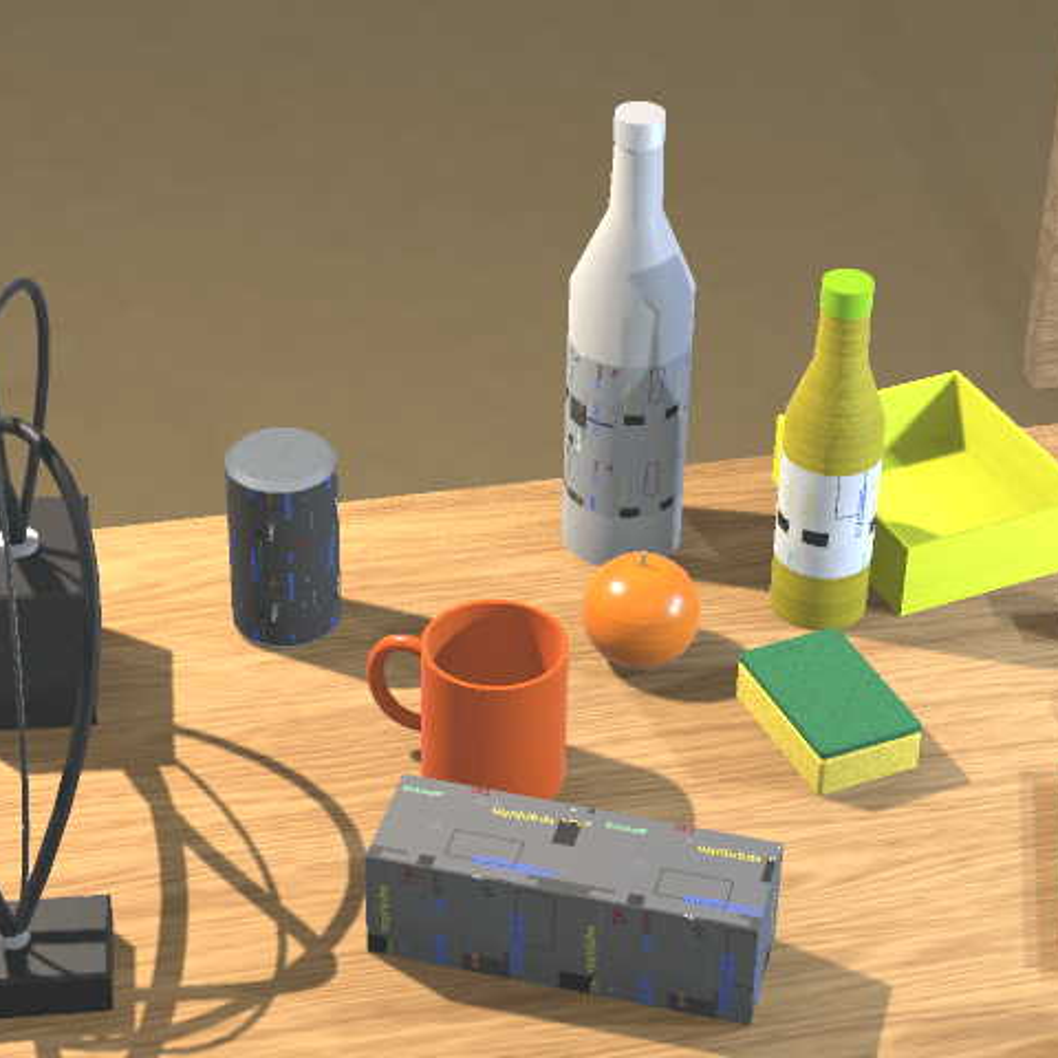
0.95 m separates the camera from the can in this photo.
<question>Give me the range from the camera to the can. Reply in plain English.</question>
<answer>0.95 m.</answer>
